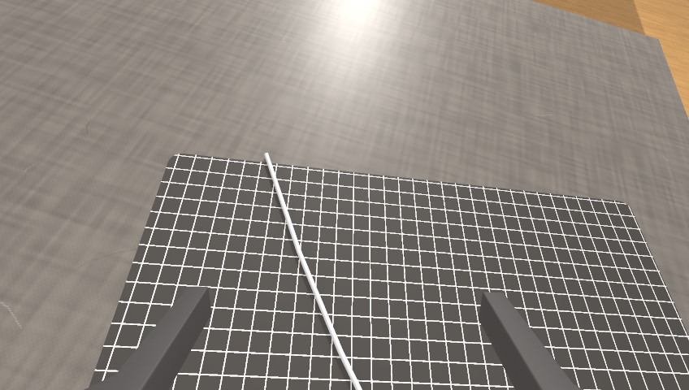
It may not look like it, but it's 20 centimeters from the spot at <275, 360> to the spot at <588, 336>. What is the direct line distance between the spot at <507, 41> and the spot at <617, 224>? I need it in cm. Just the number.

22.9

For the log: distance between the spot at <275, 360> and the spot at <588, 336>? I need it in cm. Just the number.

20

